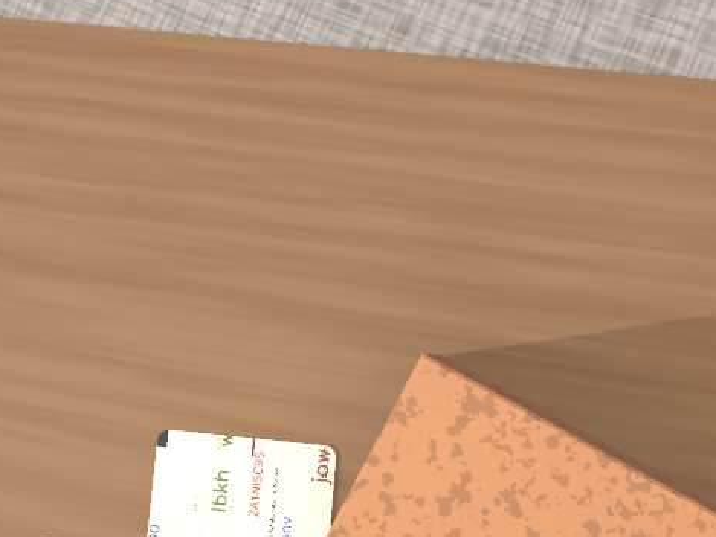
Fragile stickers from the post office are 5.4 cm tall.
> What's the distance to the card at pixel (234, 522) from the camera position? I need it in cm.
roughly 25.8 cm
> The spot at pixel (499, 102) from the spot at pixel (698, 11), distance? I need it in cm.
roughly 6 cm
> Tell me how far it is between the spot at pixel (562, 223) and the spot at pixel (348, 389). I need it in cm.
roughly 7.6 cm
